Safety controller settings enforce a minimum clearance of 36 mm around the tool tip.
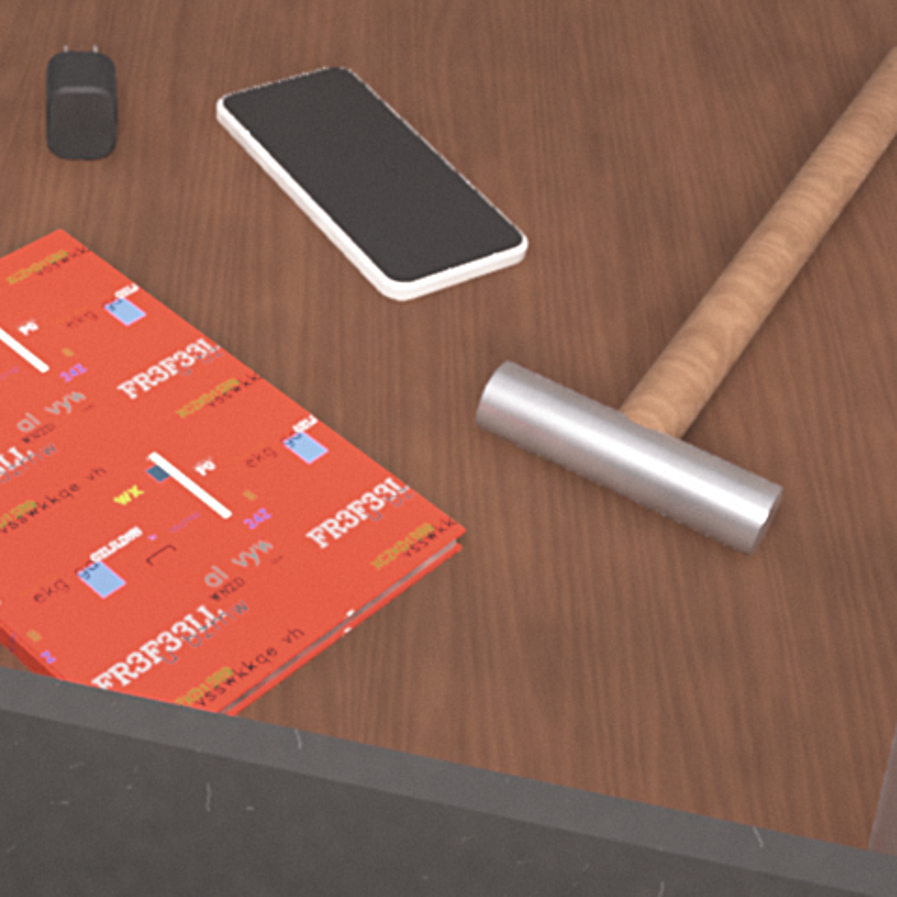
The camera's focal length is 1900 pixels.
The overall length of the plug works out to 45 mm.
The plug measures 29 mm across.
